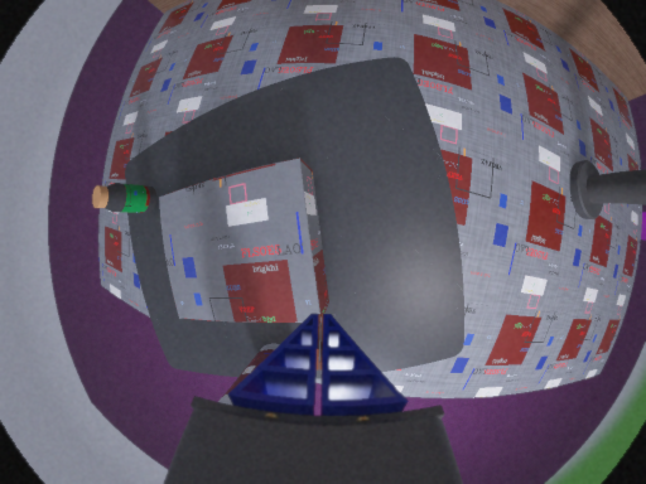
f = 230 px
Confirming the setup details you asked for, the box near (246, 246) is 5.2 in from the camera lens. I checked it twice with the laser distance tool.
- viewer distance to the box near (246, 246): 5.2 in
